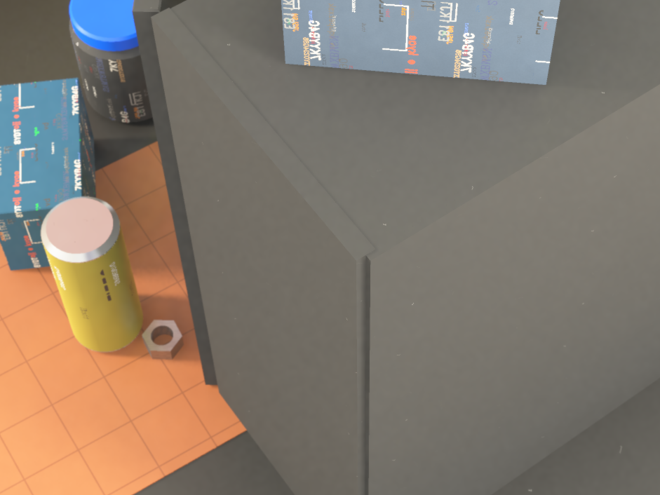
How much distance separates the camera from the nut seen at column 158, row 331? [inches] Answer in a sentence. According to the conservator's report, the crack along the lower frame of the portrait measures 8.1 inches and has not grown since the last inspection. Along the camera's viewing axis, the nut seen at column 158, row 331 is 43.4 inches out.
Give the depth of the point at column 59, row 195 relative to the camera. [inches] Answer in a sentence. The depth of the point at column 59, row 195 is 42.6 inches.
